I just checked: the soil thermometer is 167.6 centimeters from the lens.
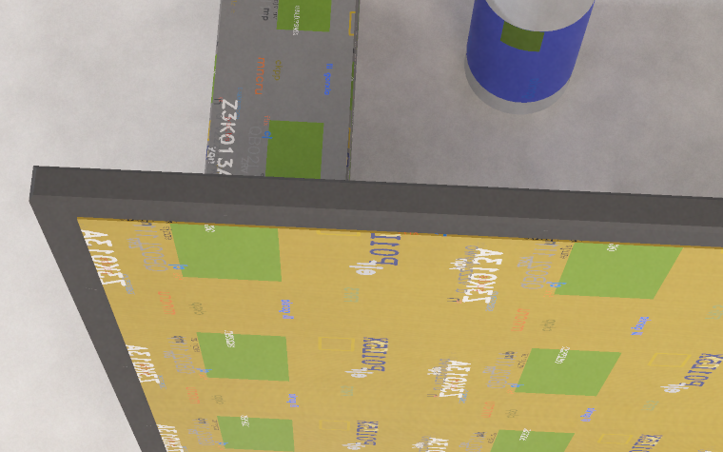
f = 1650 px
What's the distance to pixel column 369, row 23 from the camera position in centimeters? The distance between the lens and pixel column 369, row 23 is 88.3 centimeters.
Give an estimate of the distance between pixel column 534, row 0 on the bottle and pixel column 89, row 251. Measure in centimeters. Pixel column 534, row 0 on the bottle and pixel column 89, row 251 are 43 centimeters apart.
